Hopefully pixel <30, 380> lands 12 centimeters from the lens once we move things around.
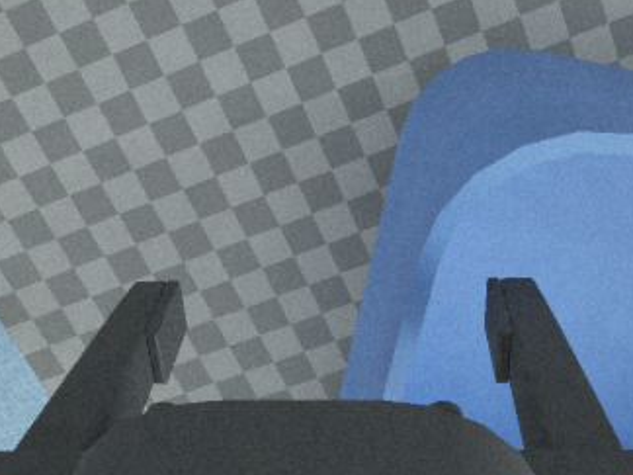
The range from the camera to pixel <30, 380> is 114 centimeters.
